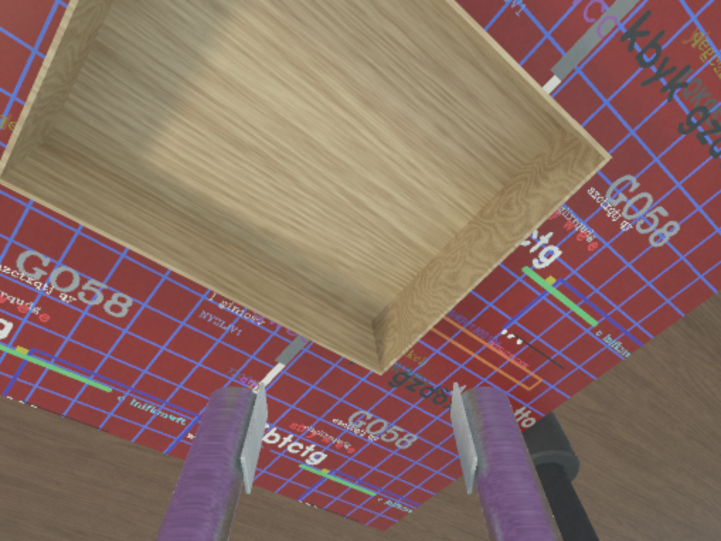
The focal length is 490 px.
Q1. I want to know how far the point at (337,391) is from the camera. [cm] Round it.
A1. 48 centimetres

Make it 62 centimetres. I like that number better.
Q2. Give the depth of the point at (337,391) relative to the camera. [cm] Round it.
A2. 48 centimetres

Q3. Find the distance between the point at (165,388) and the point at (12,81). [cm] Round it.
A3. 28 centimetres

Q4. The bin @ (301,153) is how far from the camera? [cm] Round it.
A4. 34 centimetres

